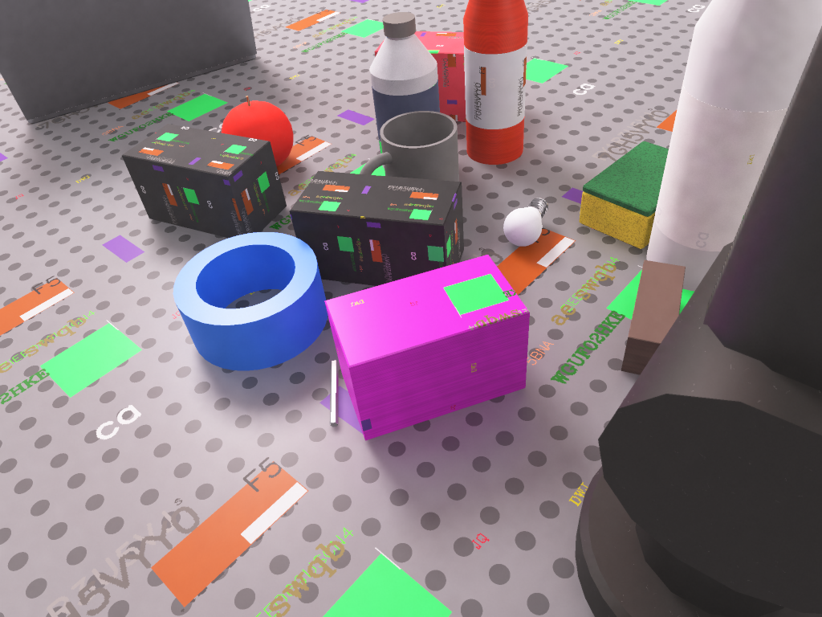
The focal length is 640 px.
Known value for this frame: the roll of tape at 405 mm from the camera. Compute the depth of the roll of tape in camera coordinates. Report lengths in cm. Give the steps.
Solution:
Depth = 40.5 cm, as given
So the depth is 40.5 cm.
